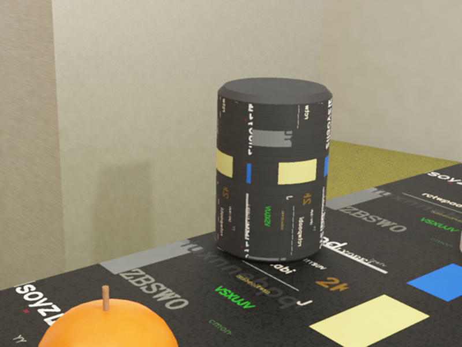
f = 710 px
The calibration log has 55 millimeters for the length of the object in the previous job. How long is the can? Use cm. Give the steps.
Distance ≈ 46.5 cm
Endpoints: (272, 264), (275, 77)
Span in the image = √((275 − 272)² + (264 − 77)²) = 187 px
True span = distance × span in the image / focal length = 46.5 × 187 / 710 = 12.2 cm
